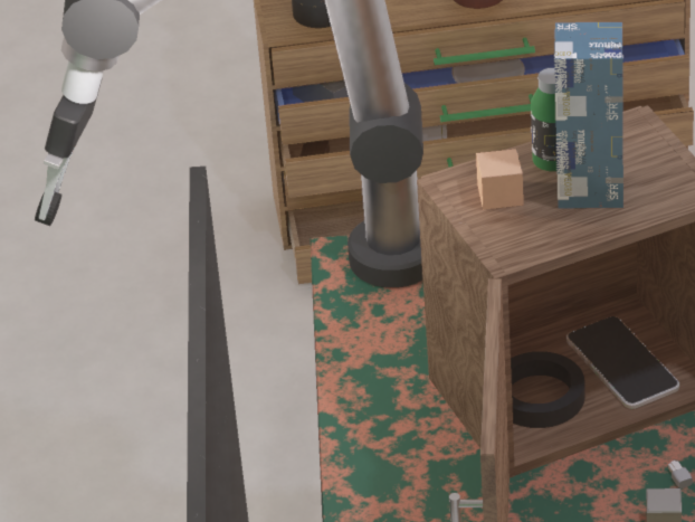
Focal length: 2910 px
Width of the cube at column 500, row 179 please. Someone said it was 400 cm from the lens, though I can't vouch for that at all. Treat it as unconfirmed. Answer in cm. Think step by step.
Distance from the camera ≈ 314.0 cm
Edges: (477, 181), (522, 176)
Apparent span = √((522 − 477)² + (181 − 176)²) = 45 px
True span = distance from the camera × apparent span / focal length = 314.0 × 45 / 2910 = 4.9 cm
